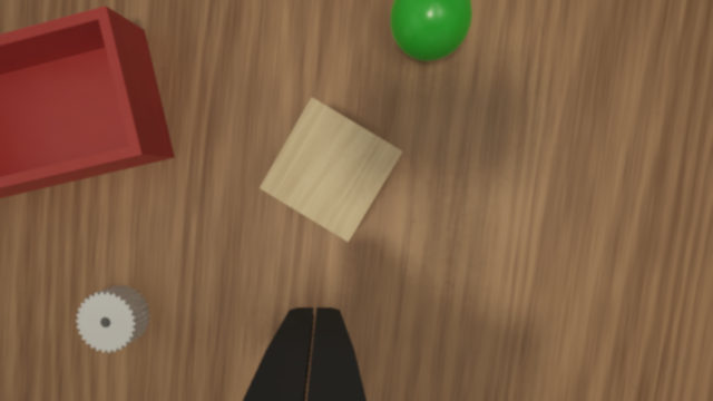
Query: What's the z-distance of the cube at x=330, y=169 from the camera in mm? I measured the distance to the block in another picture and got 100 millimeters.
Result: 185 millimeters
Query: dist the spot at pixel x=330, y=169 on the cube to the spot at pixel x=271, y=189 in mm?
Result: 30 millimeters
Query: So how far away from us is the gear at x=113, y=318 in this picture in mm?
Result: 234 millimeters
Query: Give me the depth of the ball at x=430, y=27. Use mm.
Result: 189 millimeters
